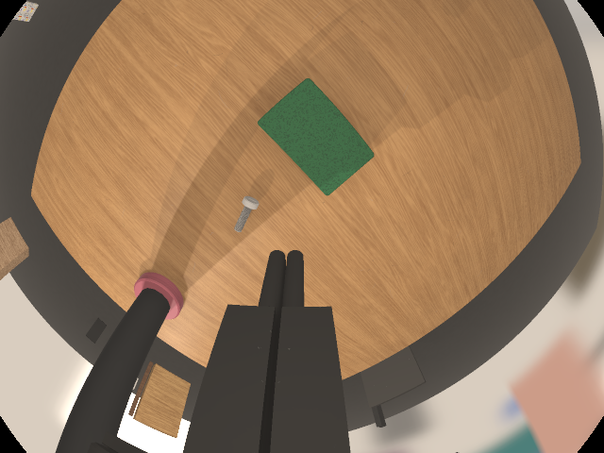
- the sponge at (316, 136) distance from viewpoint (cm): 19.6
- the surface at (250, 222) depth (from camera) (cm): 26.6
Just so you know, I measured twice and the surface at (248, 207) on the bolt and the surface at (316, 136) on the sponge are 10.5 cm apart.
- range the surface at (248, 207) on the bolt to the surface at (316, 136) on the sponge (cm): 10.5
